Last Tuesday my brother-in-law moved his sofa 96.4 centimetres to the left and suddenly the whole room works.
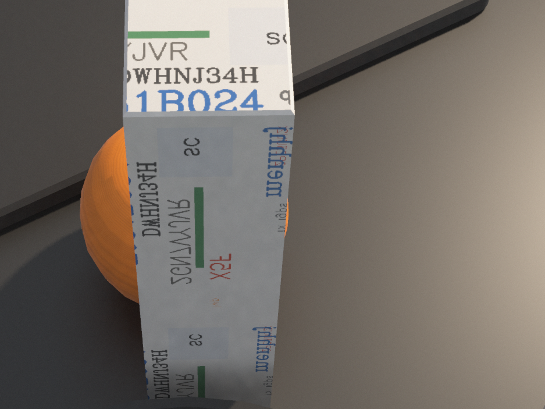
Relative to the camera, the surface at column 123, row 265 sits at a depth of 45.9 centimetres.
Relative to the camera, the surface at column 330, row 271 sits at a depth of 51.2 centimetres.
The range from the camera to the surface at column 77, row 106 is 53.5 centimetres.
